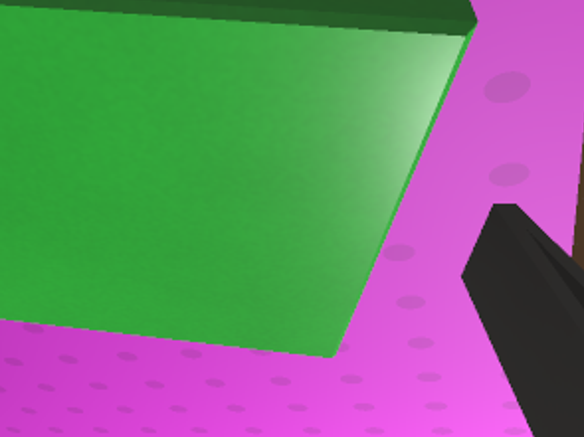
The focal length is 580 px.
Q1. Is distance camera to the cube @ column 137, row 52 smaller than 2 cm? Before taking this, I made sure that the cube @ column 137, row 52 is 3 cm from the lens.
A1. no

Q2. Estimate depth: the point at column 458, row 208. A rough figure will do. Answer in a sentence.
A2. The camera is 11 cm from the point at column 458, row 208.

